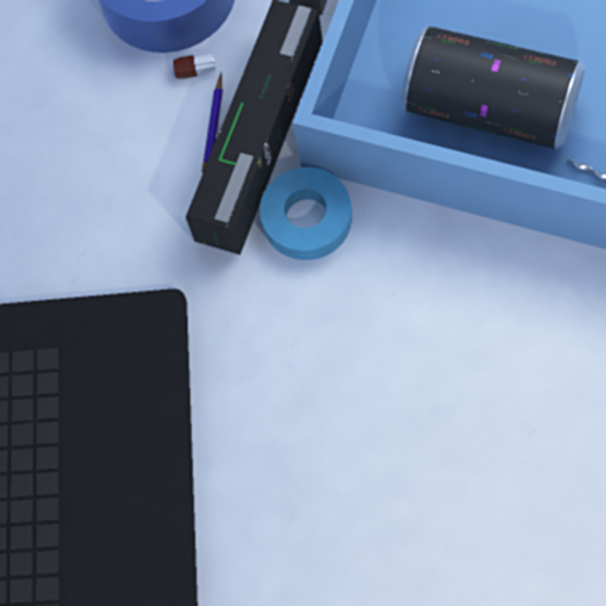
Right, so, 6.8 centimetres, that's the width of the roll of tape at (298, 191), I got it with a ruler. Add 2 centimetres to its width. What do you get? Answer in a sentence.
That comes to 8.8 centimetres.
